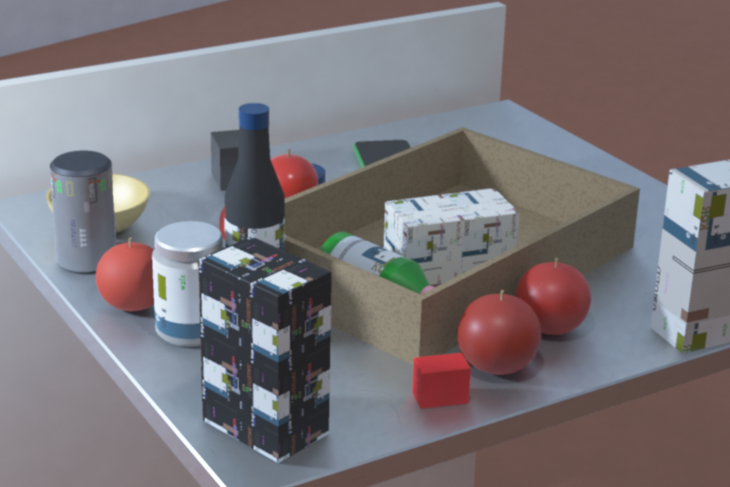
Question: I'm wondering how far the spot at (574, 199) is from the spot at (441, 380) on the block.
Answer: 0.44 metres

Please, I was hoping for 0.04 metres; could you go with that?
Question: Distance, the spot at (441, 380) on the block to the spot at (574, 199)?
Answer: 0.44 metres

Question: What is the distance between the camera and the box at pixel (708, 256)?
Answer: 1.47 metres

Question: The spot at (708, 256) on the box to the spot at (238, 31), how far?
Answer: 3.59 metres

